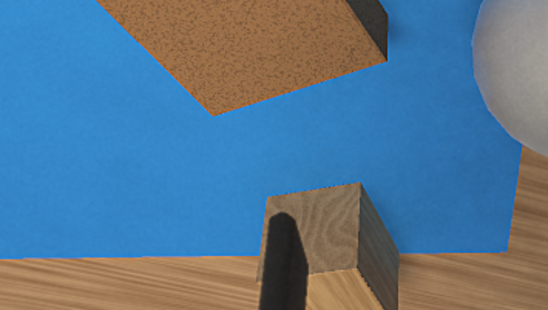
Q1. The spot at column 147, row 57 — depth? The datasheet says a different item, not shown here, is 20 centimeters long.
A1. 29.8 centimeters.

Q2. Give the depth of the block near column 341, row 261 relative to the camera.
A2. 32.4 centimeters.

